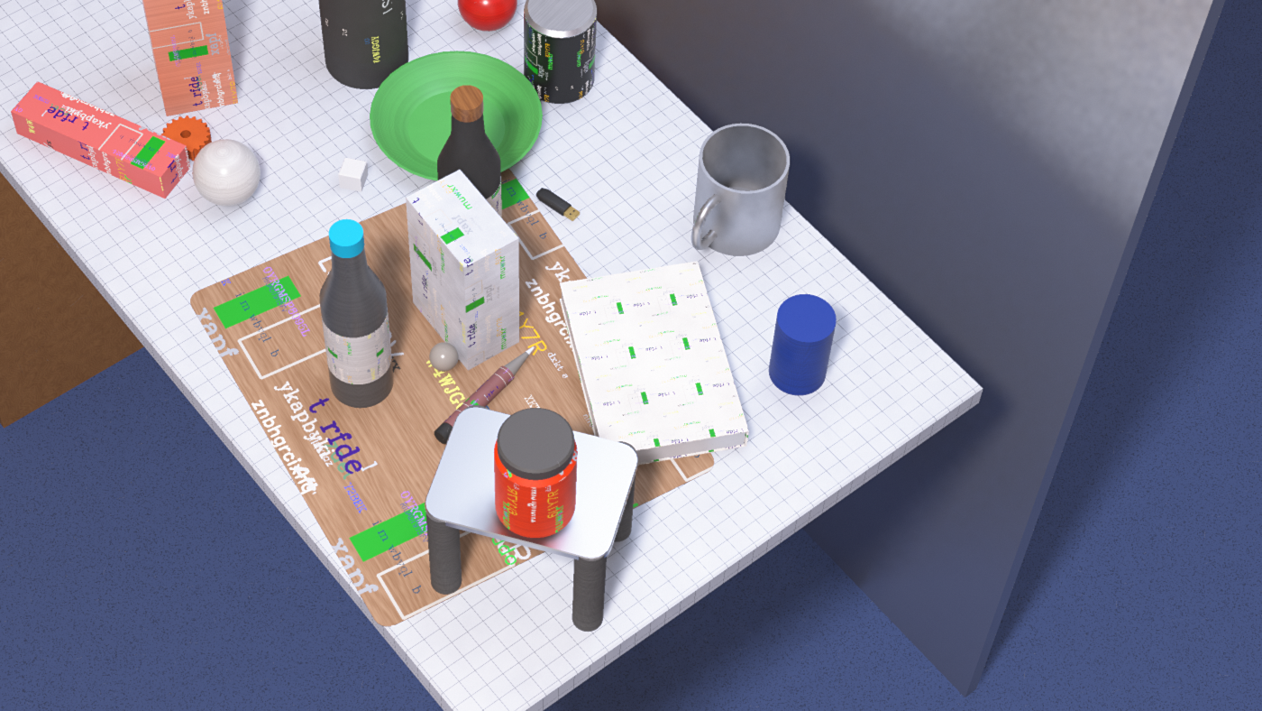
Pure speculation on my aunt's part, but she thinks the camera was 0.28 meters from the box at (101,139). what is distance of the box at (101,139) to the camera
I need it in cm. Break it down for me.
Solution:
Real size ≈ 18.6 cm
Edges: (18, 103), (183, 175)
Apparent size = √((183 − 18)² + (175 − 103)²) = 180 px
Focal length ≈ 2270 px
Depth = focal length × real size ÷ apparent size = 2270 × 18.6 ÷ 180 = 234.6 cm
